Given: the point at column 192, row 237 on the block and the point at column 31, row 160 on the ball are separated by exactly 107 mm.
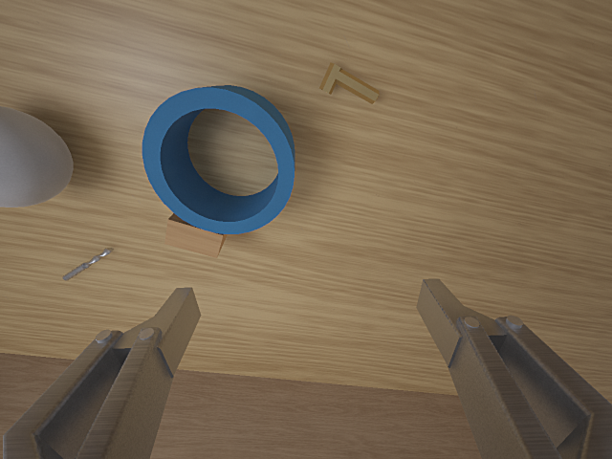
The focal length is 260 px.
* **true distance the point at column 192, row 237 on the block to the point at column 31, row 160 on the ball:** 107 mm
